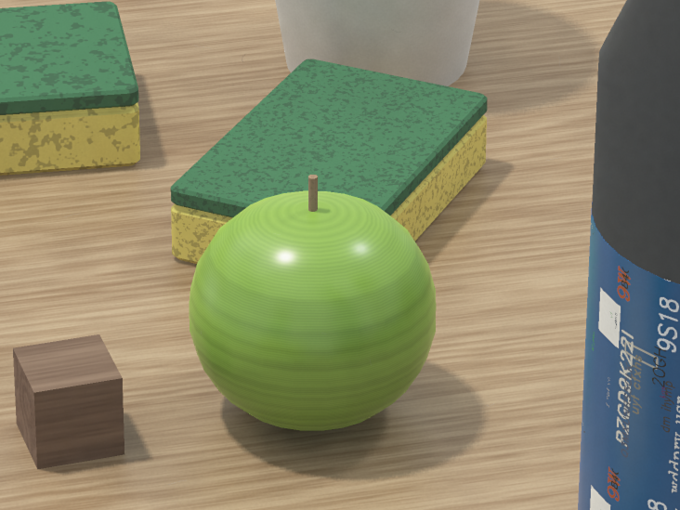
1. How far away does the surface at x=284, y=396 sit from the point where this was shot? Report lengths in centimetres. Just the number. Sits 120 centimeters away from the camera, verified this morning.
120
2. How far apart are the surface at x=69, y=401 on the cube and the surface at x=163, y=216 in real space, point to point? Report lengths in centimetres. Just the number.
18.5
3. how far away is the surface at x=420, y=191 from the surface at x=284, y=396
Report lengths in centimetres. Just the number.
17.3
